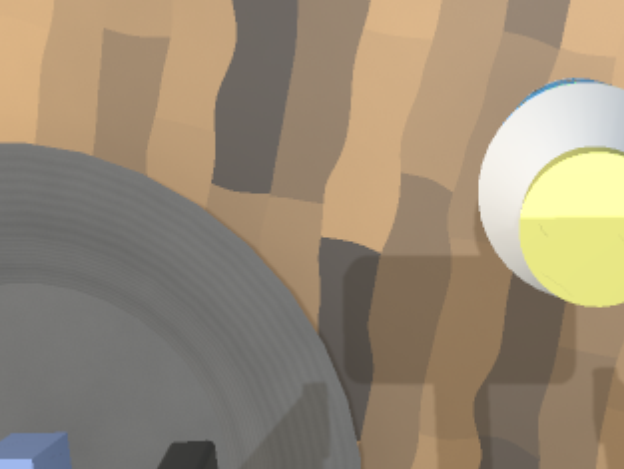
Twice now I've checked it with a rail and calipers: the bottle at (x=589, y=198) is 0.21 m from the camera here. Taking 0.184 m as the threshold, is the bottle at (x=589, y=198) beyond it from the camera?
yes

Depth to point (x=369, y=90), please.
0.43 m

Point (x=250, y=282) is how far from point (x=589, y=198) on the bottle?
0.259 m

